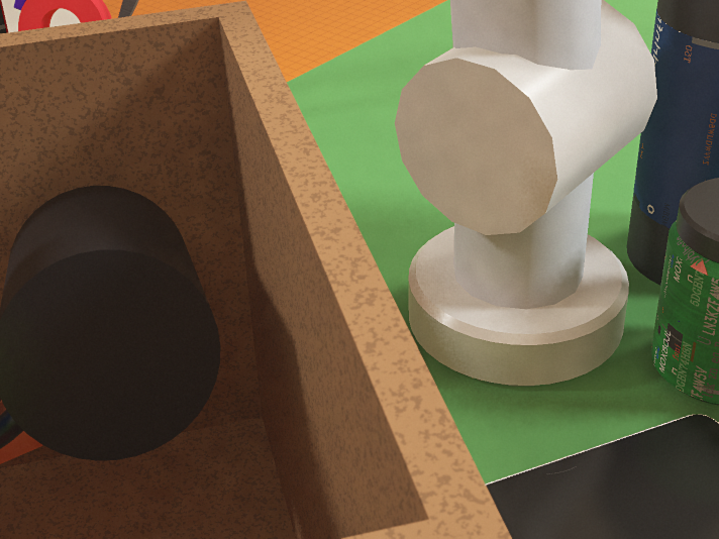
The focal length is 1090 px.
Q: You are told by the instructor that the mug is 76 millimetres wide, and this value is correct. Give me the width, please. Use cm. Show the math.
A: Physical size = 7.6 cm, as given
So the width is 7.6 cm.
